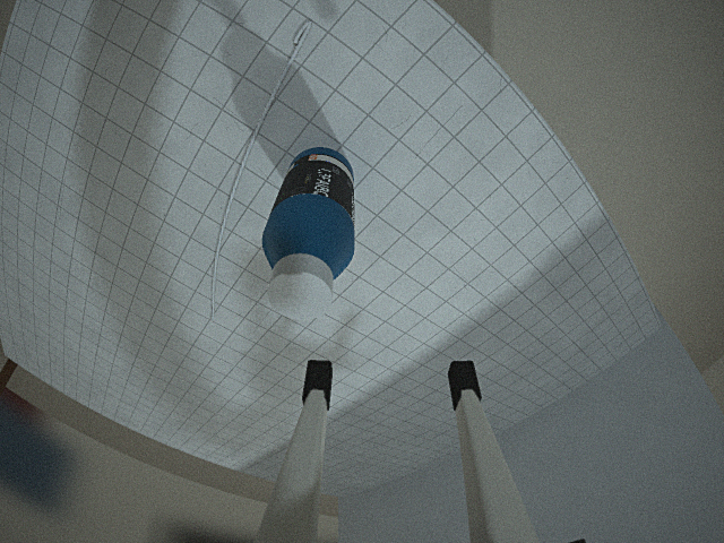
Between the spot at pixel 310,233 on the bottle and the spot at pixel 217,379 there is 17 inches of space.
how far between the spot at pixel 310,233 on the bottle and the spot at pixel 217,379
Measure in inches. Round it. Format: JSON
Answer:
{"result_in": 17}
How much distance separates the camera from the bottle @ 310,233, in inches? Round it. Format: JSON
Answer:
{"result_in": 8}
